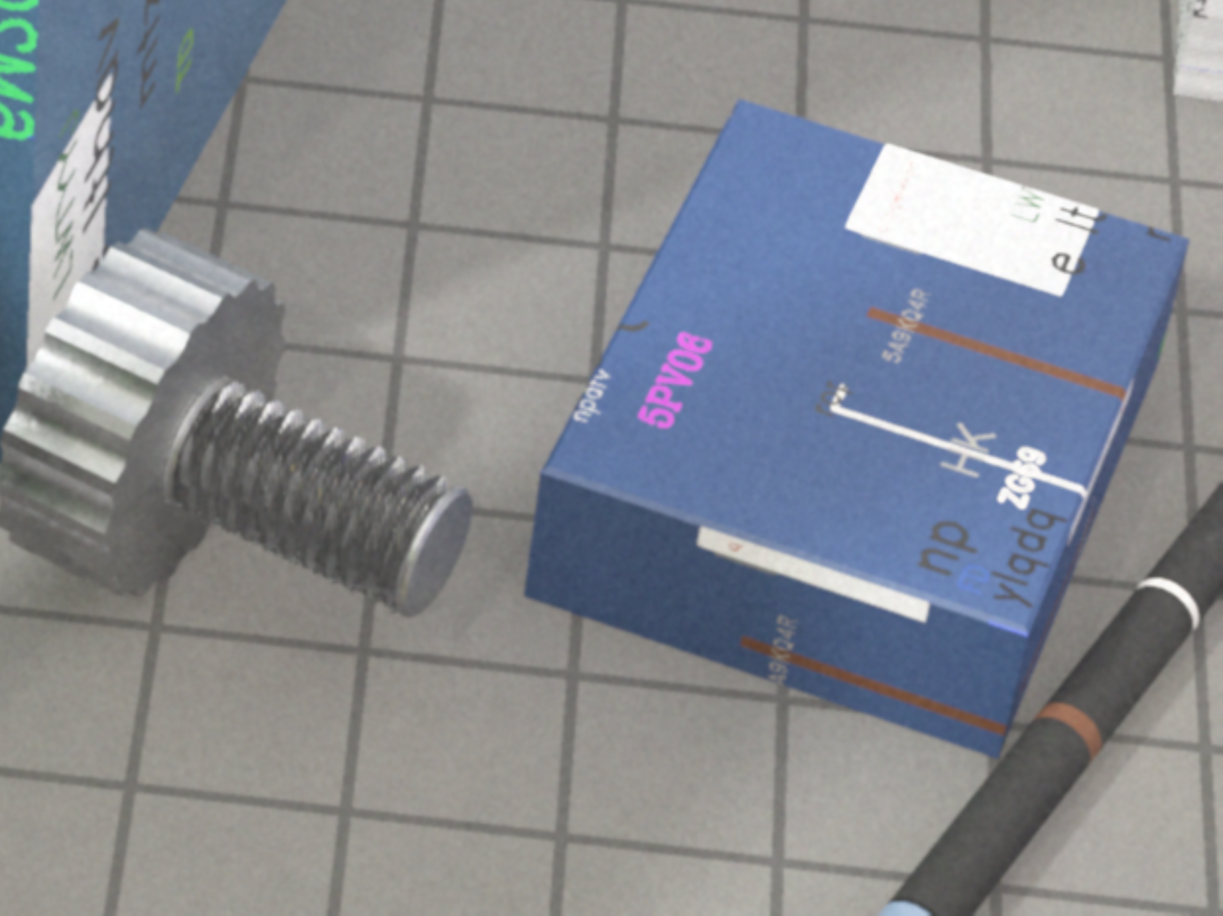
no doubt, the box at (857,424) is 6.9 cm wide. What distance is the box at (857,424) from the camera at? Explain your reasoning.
Actual size ≈ 6.9 cm (as stated)
Edges: (615, 335), (1101, 501)
Size in the image = √((1101 - 615)² + (501 - 335)²) = 514 px
Focal length ≈ 4900 px
Depth = focal length × actual size / size in the image = 4900 × 6.9 / 514 = 65.8 cm
